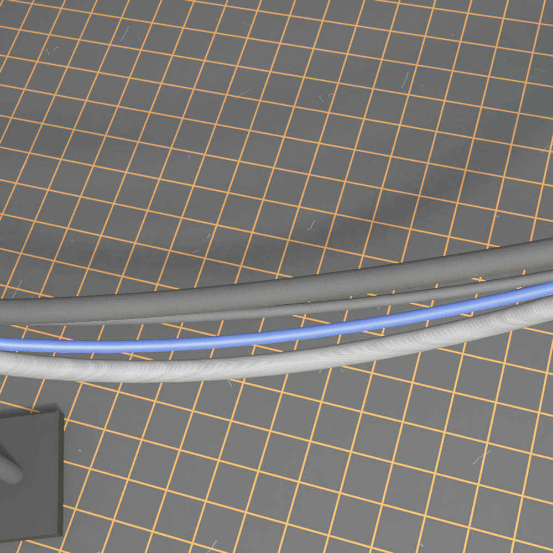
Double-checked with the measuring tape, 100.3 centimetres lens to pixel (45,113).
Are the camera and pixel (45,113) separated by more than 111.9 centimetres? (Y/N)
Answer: N
